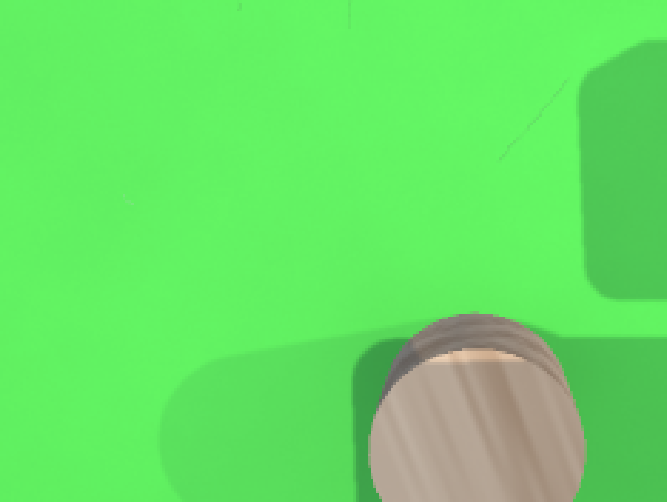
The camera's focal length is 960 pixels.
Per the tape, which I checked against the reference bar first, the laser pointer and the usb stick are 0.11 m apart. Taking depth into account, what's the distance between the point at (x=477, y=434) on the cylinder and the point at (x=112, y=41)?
The direct distance between the point at (x=477, y=434) on the cylinder and the point at (x=112, y=41) works out to 0.092 m.
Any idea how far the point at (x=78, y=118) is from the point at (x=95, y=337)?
In the real scene, the point at (x=78, y=118) and the point at (x=95, y=337) are separated by 0.04 m, point to point.
